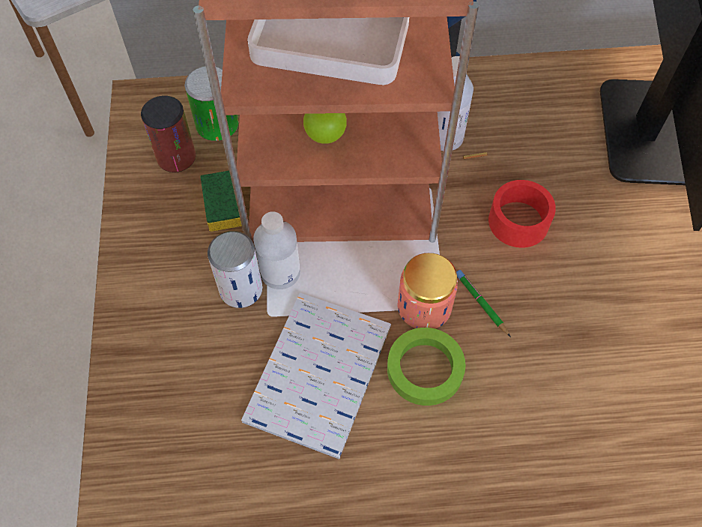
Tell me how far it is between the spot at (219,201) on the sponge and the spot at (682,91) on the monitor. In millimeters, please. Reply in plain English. ~742 mm
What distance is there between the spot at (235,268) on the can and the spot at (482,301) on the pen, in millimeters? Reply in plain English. About 373 mm apart.
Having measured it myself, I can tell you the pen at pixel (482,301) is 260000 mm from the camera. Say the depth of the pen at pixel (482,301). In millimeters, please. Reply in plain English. That 260000 mm doesn't fit this picture. I'd estimate 1186 mm.
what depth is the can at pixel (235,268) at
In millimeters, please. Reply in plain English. The camera is 1087 mm from the can at pixel (235,268).
